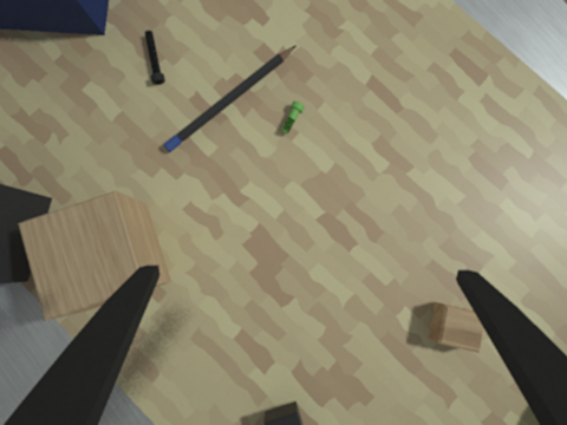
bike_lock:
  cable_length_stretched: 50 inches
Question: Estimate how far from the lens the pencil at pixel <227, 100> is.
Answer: Roughly 11.2 inches from the viewpoint.

